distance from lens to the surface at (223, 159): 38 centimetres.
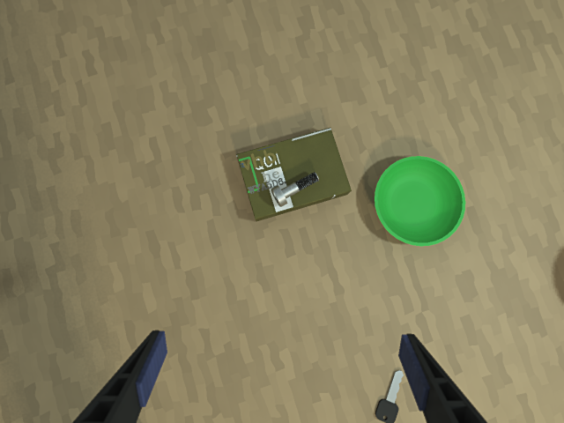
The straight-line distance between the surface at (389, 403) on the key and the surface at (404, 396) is 1.6 centimetres.
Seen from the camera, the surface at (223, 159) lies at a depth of 38 centimetres.
